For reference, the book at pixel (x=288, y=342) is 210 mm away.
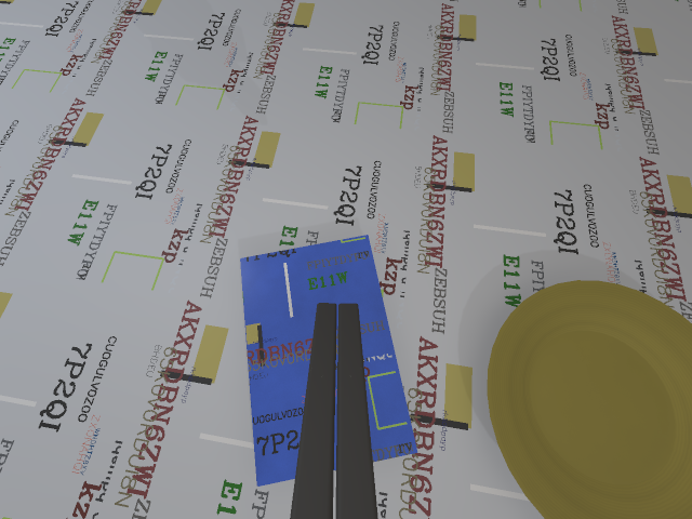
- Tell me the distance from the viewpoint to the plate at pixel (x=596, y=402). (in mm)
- 201 mm
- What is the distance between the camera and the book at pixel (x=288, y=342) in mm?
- 210 mm
